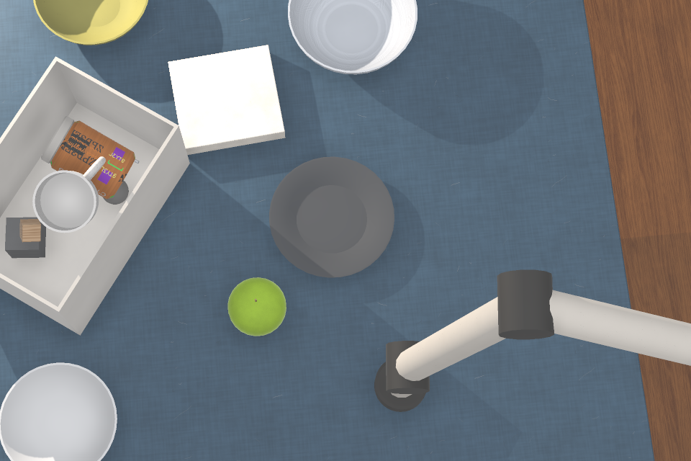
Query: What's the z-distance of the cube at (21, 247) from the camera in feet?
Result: 6.4 ft
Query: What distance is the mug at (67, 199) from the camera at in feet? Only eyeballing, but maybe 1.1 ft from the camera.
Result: 6.3 ft
